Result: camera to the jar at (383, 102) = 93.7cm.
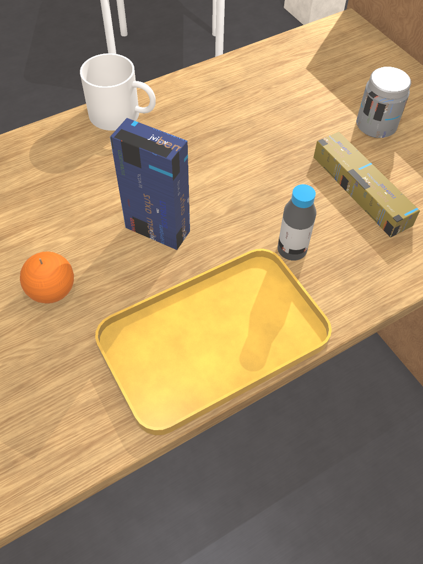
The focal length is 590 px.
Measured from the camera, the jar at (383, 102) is 93.7cm away.
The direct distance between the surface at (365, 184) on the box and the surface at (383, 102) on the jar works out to 15cm.
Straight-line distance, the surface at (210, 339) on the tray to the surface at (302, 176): 33.4cm.
